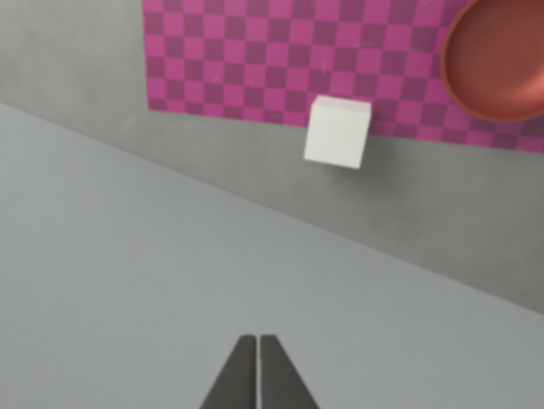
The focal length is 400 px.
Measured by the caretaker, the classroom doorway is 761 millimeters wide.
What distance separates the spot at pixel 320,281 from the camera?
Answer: The spot at pixel 320,281 has a depth from the camera of 1462 millimeters.
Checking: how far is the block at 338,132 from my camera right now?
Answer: Measured from the camera, the block at 338,132 is 300 millimeters away.
